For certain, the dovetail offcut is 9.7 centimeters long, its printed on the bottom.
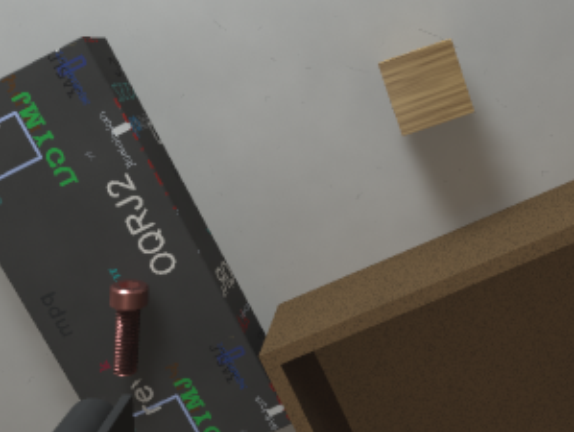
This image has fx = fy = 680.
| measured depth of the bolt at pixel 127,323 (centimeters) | 36 |
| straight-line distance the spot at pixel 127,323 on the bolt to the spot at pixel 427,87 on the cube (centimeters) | 19 |
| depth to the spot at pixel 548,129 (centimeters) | 35 |
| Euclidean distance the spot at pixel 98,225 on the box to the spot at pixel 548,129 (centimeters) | 24 |
